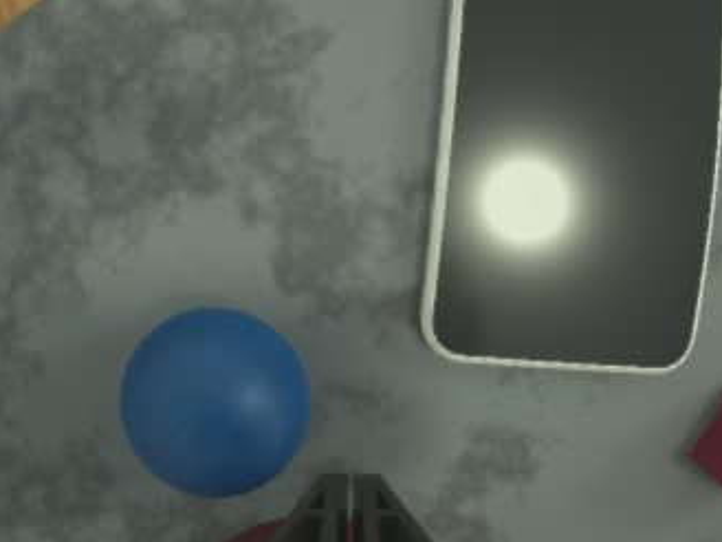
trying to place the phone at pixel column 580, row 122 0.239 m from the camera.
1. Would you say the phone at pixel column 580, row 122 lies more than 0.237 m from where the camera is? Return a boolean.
false
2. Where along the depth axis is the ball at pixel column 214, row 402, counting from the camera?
0.126 m
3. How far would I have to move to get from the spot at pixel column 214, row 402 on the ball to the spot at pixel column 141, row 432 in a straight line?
0.018 m
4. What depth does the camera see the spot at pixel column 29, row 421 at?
0.168 m
